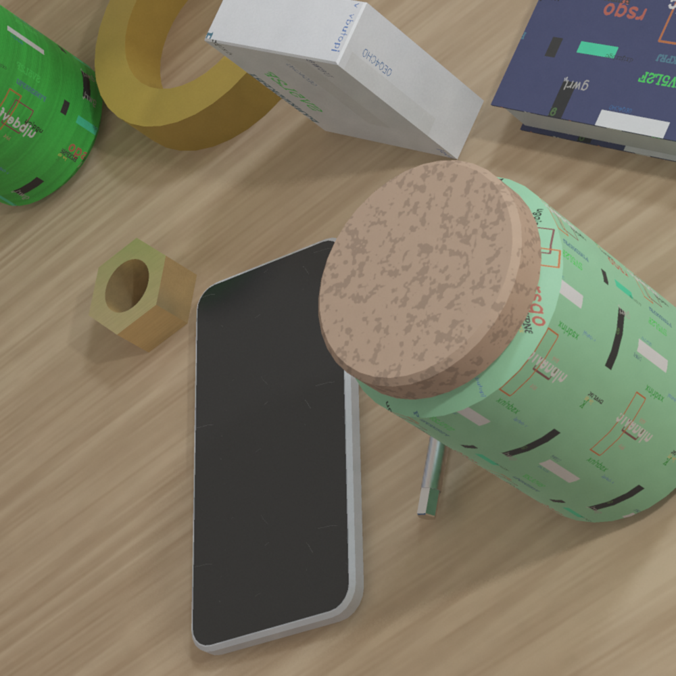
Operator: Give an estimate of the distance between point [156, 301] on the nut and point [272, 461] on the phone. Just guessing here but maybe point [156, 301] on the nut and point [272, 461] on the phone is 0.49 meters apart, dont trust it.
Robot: 0.097 meters
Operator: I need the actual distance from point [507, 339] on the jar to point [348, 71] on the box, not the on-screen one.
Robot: 0.185 meters
